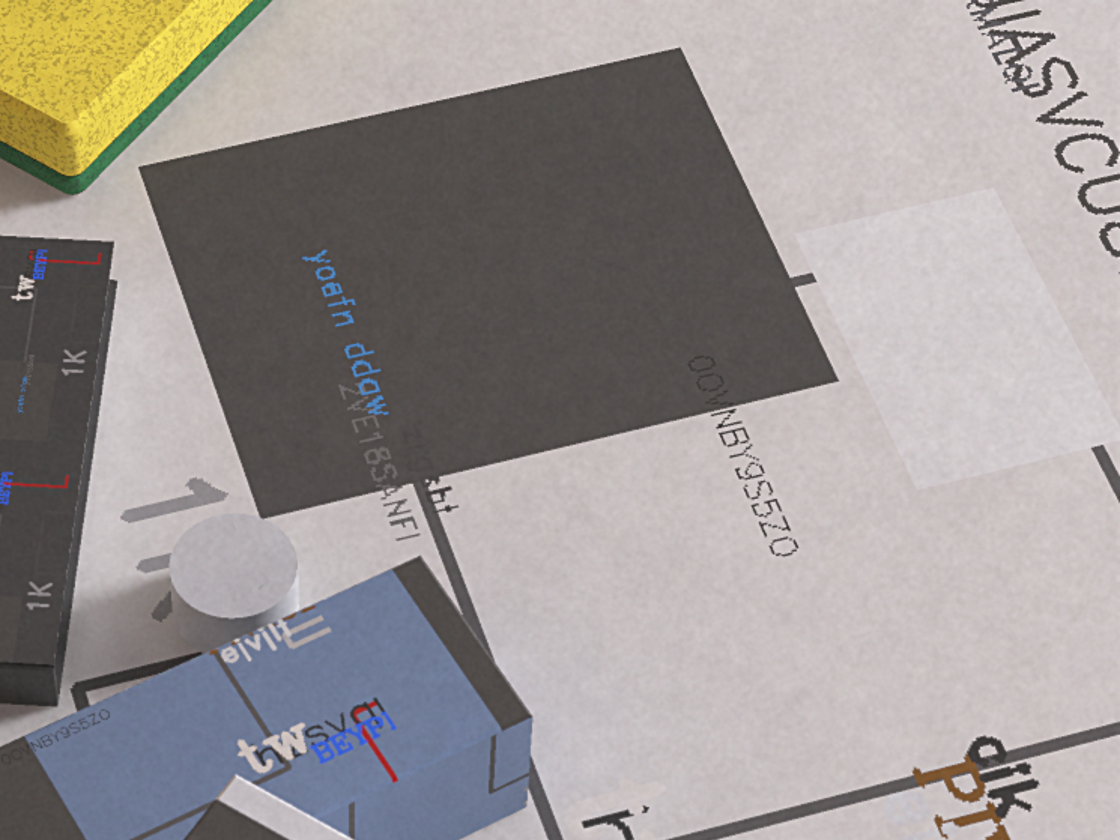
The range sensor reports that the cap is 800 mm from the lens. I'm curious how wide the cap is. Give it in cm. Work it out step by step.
Distance = 80.0 cm (as stated)
Edge pixels: (171, 601), (291, 546)
Span in pixels = √((291 − 171)² + (601 − 546)²) = 132 px
Focal length ≈ 3660 px
Physical span = distance × span in pixels / focal length = 80.0 × 132 / 3660 = 2.9 cm
